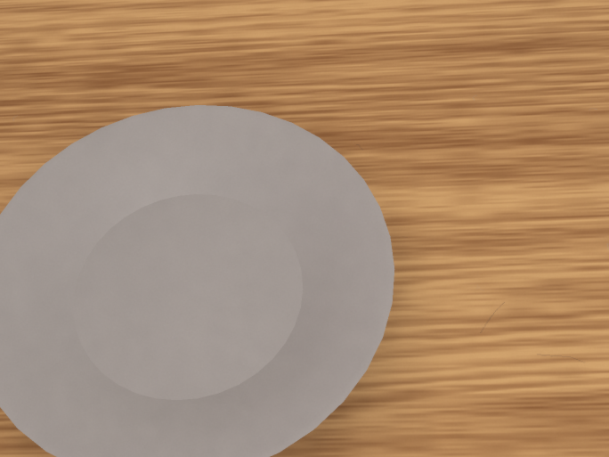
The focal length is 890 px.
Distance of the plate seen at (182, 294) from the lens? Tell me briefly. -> About 366 mm.
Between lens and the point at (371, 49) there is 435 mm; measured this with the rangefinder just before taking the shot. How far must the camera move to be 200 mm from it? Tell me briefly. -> That would be 235 mm.
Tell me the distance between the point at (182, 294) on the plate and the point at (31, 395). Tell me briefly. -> I get 72 mm.
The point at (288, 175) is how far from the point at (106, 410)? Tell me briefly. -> 124 mm
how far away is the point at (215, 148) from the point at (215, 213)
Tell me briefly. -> Straight line: 30 mm.
